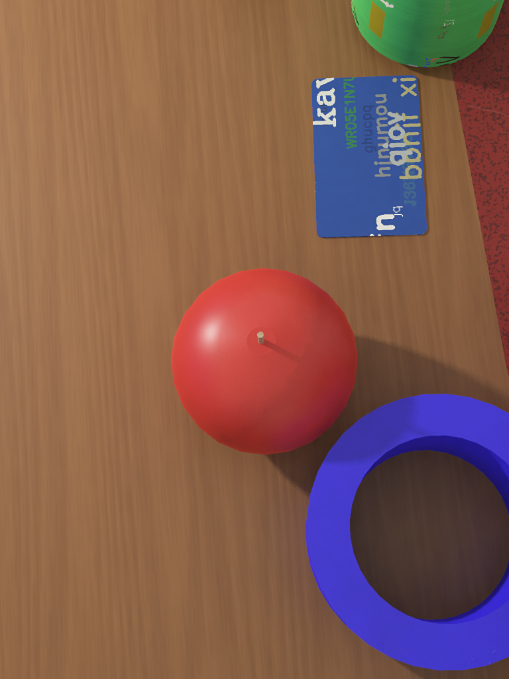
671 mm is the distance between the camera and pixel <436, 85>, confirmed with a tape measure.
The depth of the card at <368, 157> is 659 mm.
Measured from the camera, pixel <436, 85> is 671 mm away.
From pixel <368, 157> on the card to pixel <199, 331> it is 196 mm.
